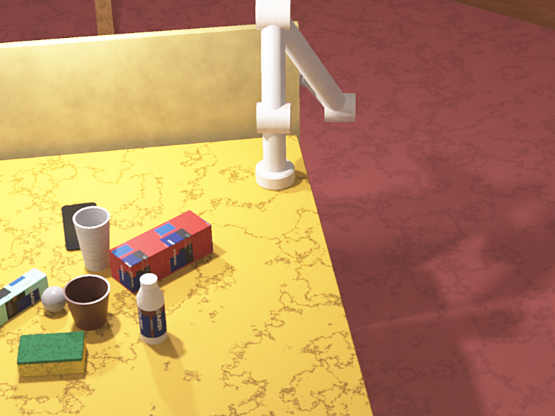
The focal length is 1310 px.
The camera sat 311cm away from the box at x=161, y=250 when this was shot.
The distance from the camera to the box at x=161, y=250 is 311cm.
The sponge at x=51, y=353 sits 287cm from the camera.
